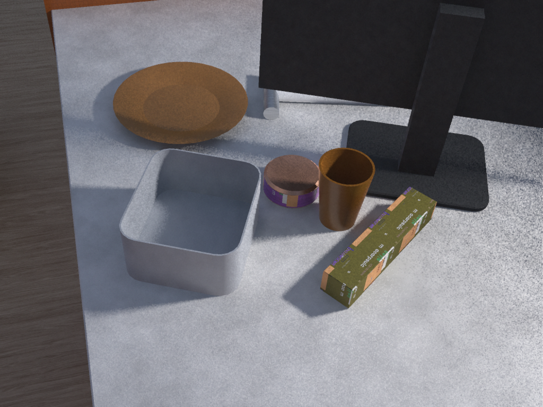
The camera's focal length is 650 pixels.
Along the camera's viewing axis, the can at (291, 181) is 937 mm out.
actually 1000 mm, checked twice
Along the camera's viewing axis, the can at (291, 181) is 1000 mm out.
